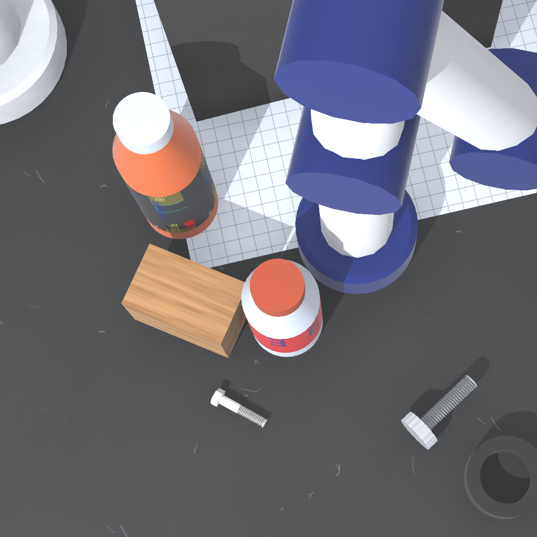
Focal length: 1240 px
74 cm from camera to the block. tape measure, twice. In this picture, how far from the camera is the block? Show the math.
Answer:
Distance from the camera ≈ 74.0 cm (from the question)
No estimate is needed, so the answer is 74.0 cm.
